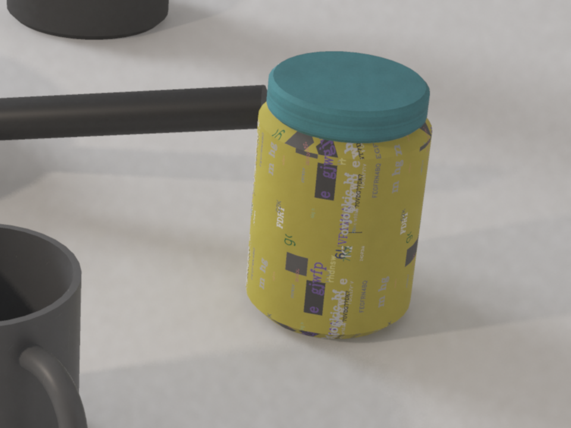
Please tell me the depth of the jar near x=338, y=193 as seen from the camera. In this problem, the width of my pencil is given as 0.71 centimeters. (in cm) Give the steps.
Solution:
Real span ≈ 7.6 cm
Endpoints: (252, 188), (423, 201)
Span in pixels = sqrt((423 - 252)^2 + (201 - 188)^2) = 171 px
Focal length ≈ 1610 px
Depth = focal length * real span / span in pixels = 1610 * 7.6 / 171 = 71.6 cm
